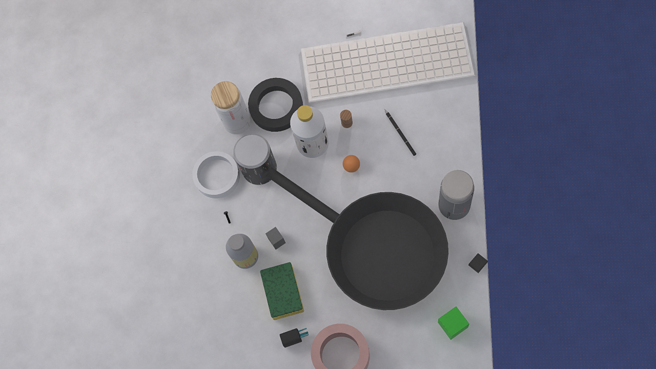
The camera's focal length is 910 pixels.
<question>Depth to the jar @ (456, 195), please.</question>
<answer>1.73 meters.</answer>
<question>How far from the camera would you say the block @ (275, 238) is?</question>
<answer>1.83 meters.</answer>
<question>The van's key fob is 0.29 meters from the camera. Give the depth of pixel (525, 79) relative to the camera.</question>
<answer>2.89 meters.</answer>
